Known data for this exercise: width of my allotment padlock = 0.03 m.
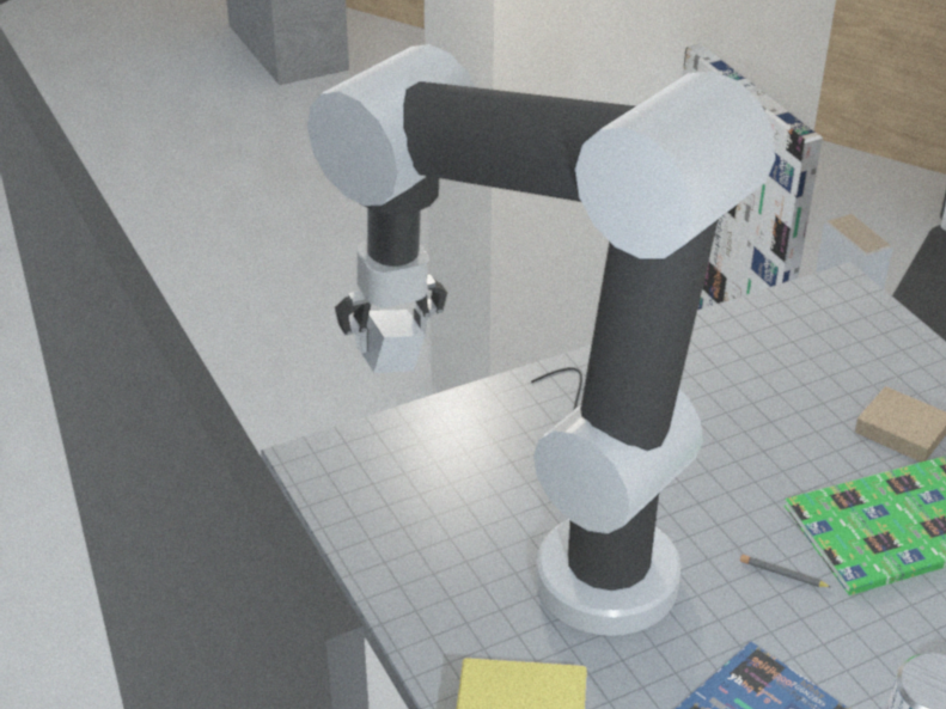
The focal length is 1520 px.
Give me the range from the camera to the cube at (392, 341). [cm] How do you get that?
Physical size ≈ 5.4 cm
Endpoints: (368, 341), (422, 341)
Size in pixels = 422 - 368 = 54 px
Distance from the camera = focal length · physical size / size in pixels = 1520 · 5.4 / 54 = 152.0 cm
